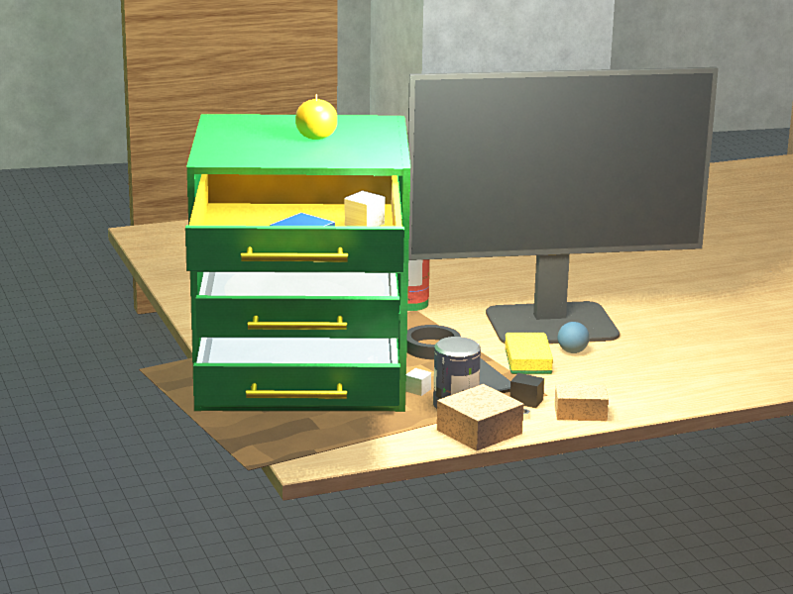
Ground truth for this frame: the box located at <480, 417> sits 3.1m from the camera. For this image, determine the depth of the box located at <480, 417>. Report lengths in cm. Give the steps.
Distance from the camera ≈ 310.0 cm, as given
So the depth is 310.0 cm.
